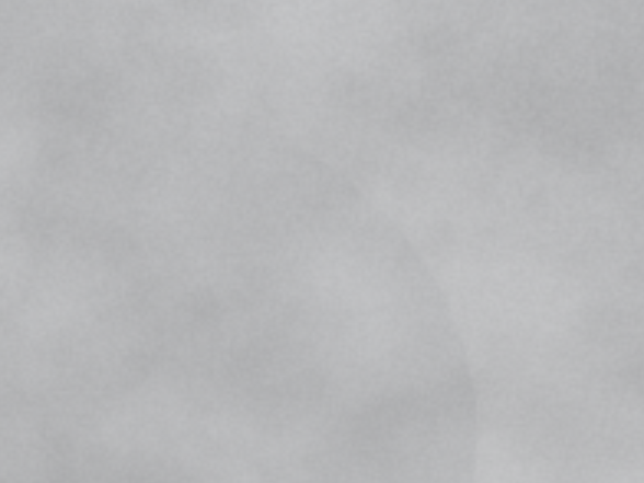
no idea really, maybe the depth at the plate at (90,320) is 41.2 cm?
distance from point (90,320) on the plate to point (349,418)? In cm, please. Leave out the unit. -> 5.1
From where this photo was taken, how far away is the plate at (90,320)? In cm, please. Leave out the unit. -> 21.9
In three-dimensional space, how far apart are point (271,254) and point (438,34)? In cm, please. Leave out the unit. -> 4.7
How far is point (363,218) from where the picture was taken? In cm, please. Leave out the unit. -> 21.5
